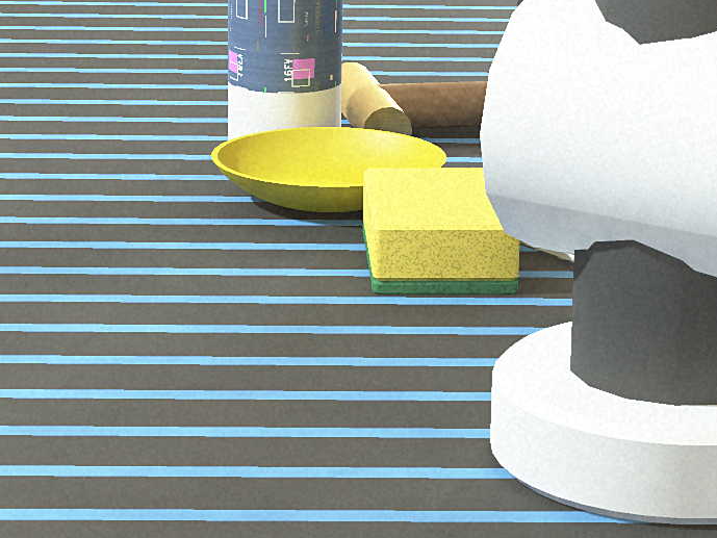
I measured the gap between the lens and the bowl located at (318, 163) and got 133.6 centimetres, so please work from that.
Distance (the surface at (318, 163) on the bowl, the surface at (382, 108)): 5.9 centimetres
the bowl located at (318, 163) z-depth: 133.6 centimetres
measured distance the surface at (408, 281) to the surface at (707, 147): 30 centimetres
